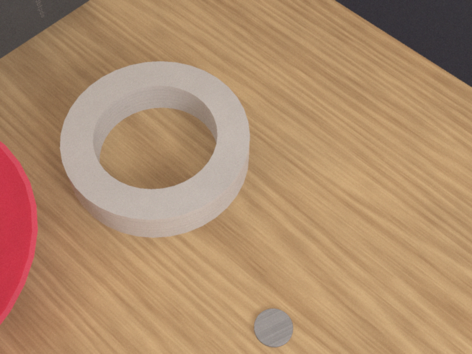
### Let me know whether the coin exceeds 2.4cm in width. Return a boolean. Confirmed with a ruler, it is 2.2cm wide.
False

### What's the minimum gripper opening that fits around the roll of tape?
11.6cm wide.

